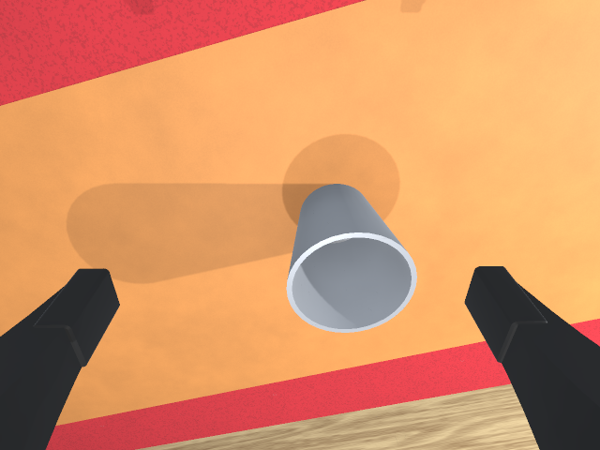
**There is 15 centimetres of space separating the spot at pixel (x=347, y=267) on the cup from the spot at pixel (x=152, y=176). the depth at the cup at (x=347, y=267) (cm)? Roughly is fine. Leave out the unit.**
27

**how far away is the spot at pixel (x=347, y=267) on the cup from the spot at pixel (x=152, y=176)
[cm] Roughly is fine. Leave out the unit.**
15

